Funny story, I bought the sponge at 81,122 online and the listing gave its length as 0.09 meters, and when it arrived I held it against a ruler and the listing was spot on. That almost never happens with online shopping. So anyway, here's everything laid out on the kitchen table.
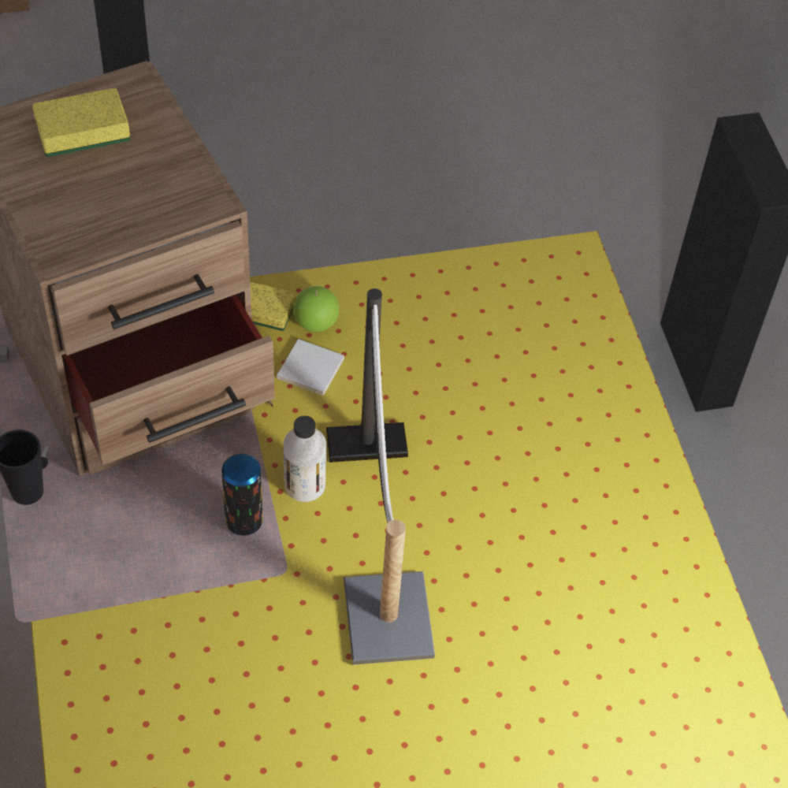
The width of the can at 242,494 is 0.04 meters.
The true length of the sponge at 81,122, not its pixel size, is 0.09 meters.
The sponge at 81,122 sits 1.64 meters from the camera.
